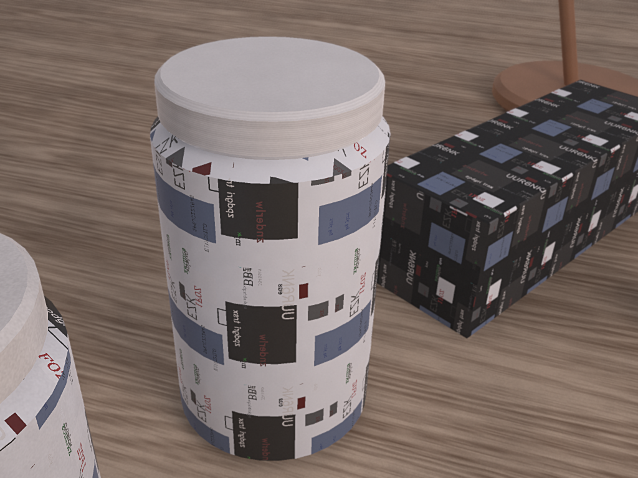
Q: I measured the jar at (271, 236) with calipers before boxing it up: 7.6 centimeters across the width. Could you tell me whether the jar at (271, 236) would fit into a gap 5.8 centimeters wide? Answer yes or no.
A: No.
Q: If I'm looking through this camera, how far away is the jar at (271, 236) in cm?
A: ~20.9 centimeters.
